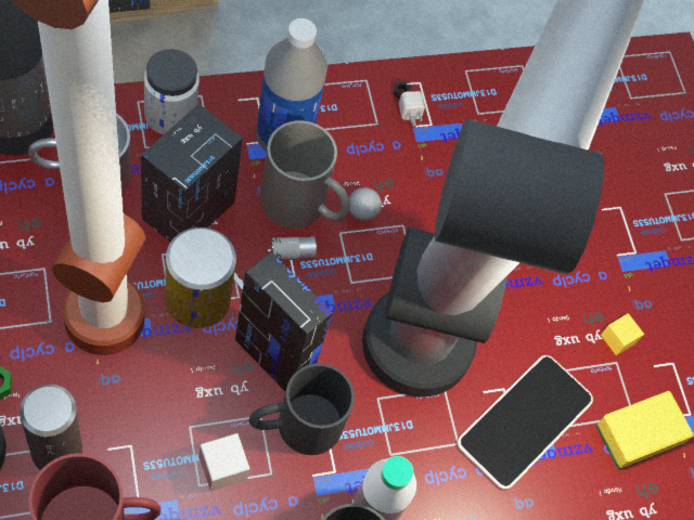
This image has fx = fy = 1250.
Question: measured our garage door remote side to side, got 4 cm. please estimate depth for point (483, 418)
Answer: 139 cm

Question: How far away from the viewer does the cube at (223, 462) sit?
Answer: 129 cm

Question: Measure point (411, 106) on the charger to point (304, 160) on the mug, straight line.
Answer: 16 cm

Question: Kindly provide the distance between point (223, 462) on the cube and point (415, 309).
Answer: 26 cm

